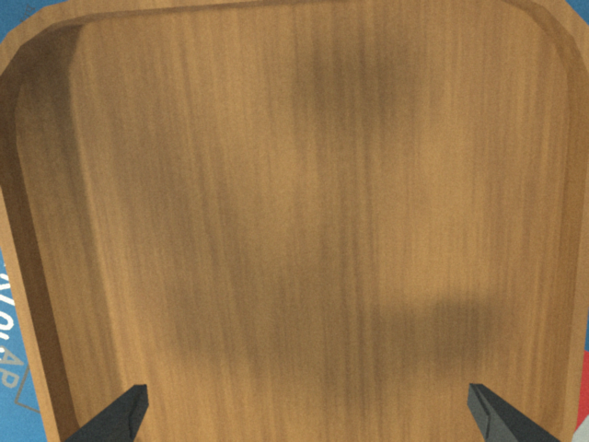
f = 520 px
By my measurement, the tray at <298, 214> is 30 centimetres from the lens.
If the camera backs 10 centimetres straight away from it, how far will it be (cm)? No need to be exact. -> 40
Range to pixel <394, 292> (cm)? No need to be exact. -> 31
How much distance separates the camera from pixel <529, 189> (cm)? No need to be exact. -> 29
